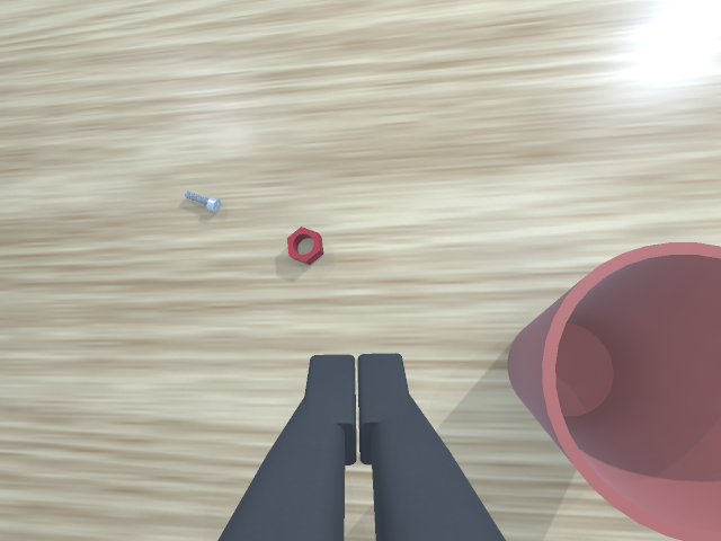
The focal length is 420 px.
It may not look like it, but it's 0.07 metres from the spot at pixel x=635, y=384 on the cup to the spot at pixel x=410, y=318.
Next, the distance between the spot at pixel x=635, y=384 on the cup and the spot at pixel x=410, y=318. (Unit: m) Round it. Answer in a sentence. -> Taking depth into account, the spot at pixel x=635, y=384 on the cup and the spot at pixel x=410, y=318 are 0.07 metres apart.
